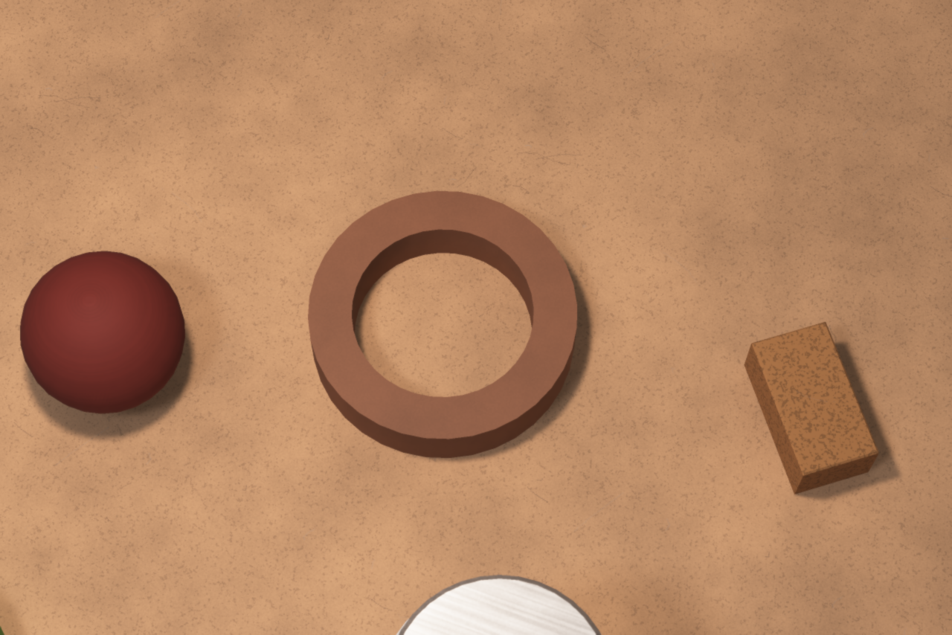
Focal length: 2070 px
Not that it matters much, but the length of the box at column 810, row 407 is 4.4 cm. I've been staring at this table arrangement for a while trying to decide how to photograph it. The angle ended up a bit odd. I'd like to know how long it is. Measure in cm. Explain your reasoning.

Actual span = 4.4 cm (from the question)
So the length is 4.4 cm.
